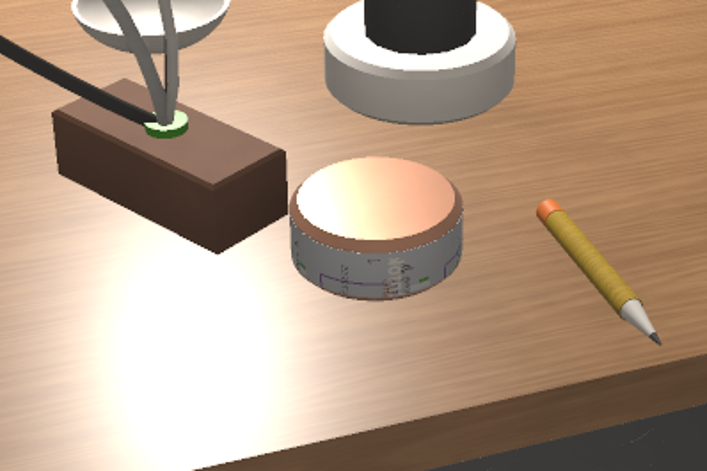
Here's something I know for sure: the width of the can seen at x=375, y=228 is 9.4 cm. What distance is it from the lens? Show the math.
True size = 9.4 cm (your figure)
Endpoints: (290, 228), (462, 228)
Apparent size = 462 - 290 = 172 px
Focal length ≈ 1740 px
Depth = focal length · true size / apparent size = 1740 · 9.4 / 172 = 95.1 cm
